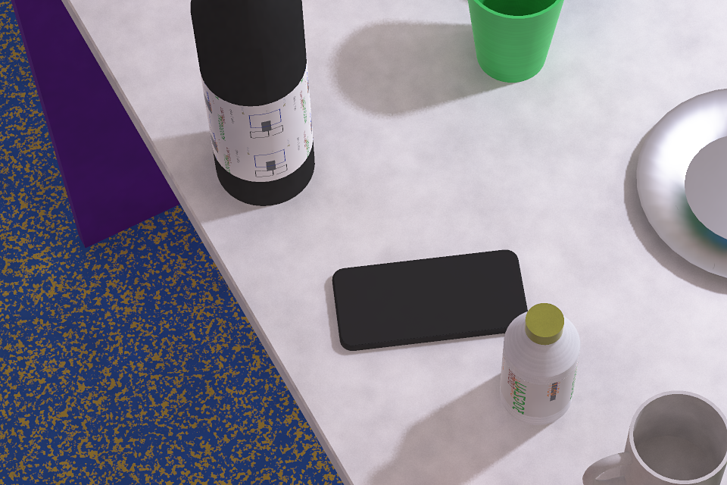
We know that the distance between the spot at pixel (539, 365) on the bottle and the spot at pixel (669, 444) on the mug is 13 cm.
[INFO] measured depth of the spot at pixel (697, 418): 140 cm.
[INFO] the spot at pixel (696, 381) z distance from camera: 147 cm.
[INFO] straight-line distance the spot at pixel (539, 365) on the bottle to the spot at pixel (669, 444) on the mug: 13 cm.
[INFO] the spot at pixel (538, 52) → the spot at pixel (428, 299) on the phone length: 23 cm.
